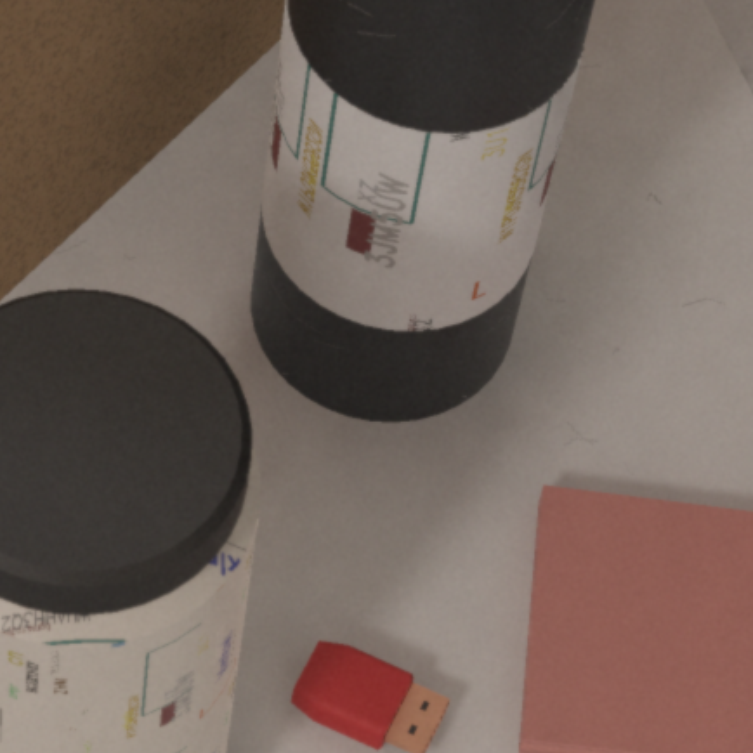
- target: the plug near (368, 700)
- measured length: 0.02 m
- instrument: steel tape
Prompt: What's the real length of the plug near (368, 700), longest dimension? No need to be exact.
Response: 0.02 m

